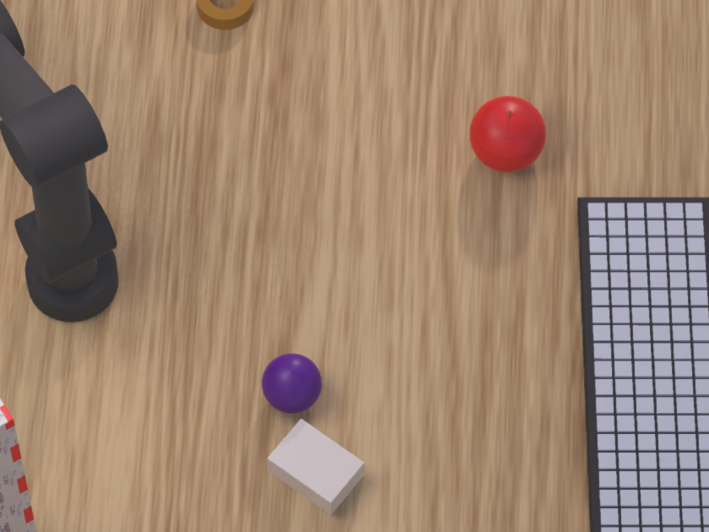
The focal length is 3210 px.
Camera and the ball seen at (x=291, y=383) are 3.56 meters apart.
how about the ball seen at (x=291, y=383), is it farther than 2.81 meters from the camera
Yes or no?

Yes

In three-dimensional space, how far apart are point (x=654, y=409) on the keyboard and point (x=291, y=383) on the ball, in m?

0.41

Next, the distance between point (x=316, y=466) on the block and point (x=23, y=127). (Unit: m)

0.52

